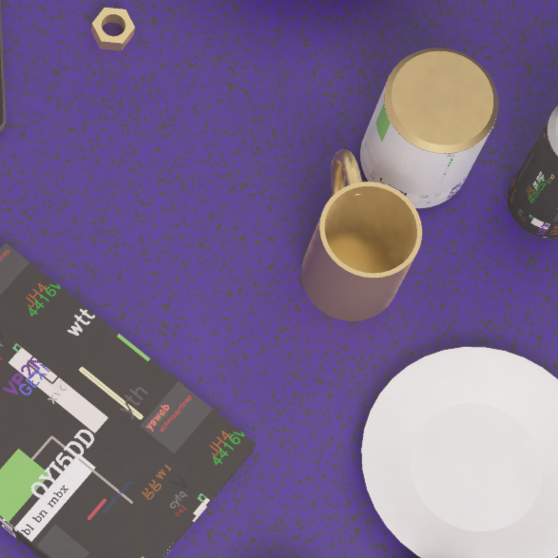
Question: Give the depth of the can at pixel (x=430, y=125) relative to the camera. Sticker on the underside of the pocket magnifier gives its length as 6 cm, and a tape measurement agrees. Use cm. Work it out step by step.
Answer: Physical span ~ 10.4 cm
Edges: (395, 188), (465, 55)
Apparent span = sqrt((465 - 395)**2 + (188 - 55)**2) = 150 px
Focal length ~ 2710 px
Depth = focal length * physical span / apparent span = 2710 * 10.4 / 150 = 187.9 cm
